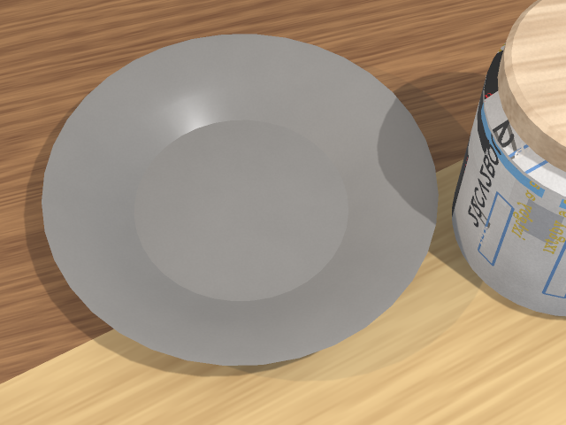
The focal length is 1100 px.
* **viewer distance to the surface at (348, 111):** 440 mm
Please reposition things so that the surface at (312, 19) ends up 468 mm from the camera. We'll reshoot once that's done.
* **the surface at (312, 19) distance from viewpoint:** 483 mm
